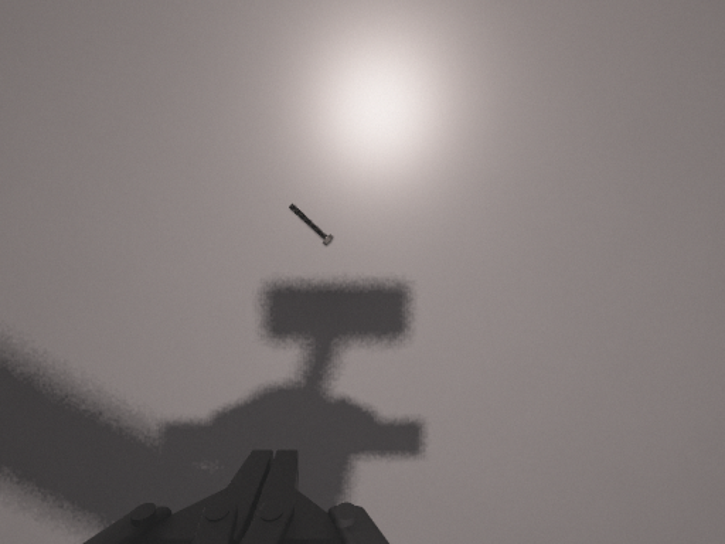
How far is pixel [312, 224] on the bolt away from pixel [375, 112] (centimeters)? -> 5.4cm
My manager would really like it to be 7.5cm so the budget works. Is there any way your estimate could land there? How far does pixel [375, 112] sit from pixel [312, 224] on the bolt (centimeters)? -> 5.4cm
